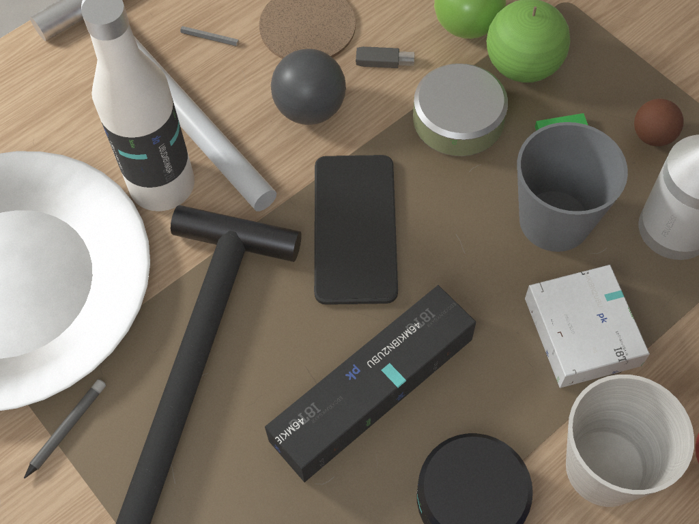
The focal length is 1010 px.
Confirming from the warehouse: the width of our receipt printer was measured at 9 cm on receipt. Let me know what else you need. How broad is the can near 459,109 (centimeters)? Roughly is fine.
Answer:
8 cm
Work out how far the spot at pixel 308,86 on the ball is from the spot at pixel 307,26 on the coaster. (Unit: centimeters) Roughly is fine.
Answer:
13 cm
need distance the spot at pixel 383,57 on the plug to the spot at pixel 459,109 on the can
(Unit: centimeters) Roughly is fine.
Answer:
11 cm
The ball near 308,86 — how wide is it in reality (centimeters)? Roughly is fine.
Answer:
7 cm
